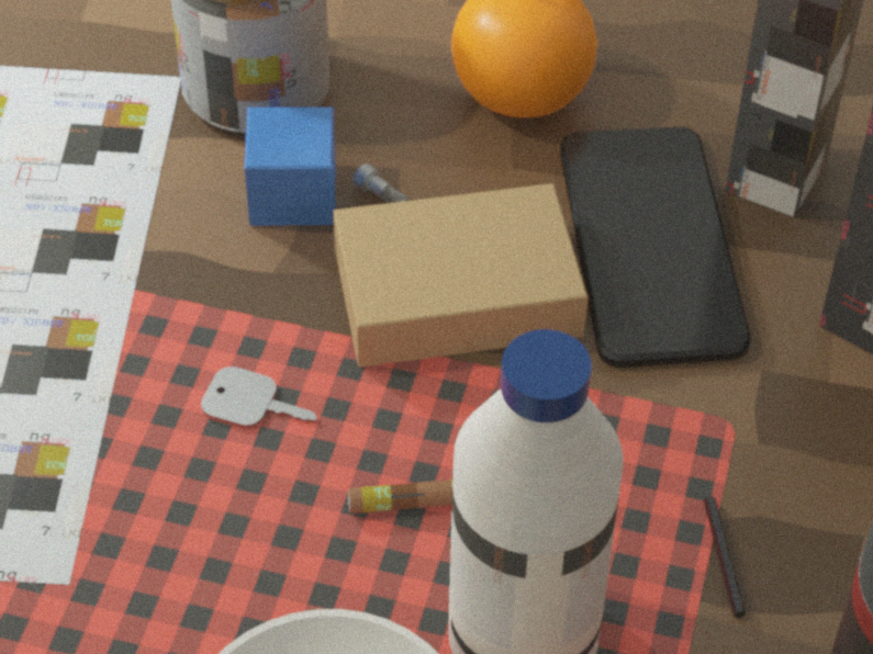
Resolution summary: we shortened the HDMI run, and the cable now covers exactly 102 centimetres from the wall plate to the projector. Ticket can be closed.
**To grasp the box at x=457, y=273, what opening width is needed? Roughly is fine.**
About 7 centimetres.

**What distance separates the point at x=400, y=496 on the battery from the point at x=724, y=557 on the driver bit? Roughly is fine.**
About 14 centimetres.

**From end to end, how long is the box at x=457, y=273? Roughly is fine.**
About 10 centimetres.

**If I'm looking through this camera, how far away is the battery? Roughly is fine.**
About 83 centimetres.

